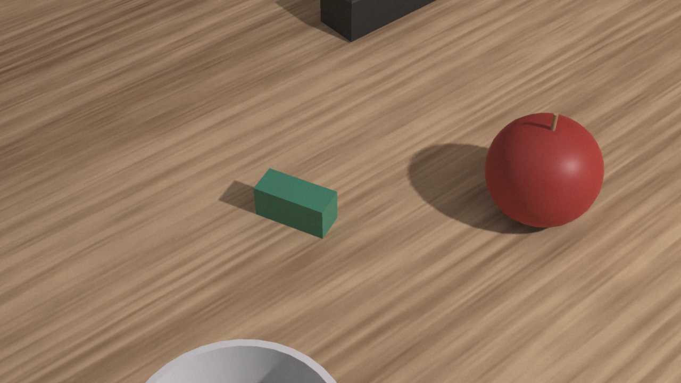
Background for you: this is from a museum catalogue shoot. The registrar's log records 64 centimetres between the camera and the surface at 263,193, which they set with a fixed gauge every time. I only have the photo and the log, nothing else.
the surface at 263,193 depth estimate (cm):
64
